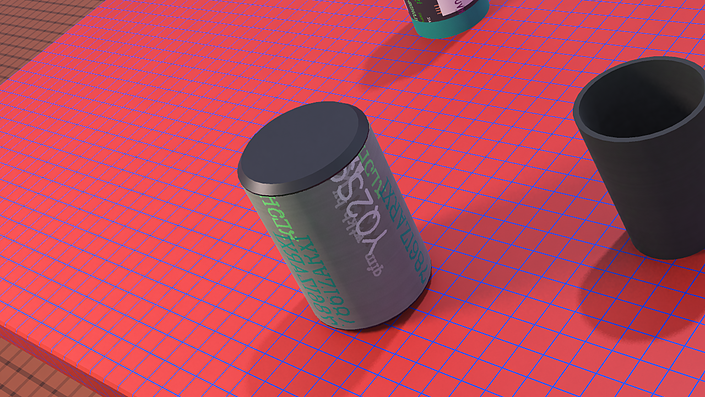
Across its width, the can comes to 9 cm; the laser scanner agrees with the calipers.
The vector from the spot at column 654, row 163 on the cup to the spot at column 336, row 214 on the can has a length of 20 cm.
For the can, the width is 9 cm.
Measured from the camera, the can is 69 cm away.
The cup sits 64 cm from the camera.
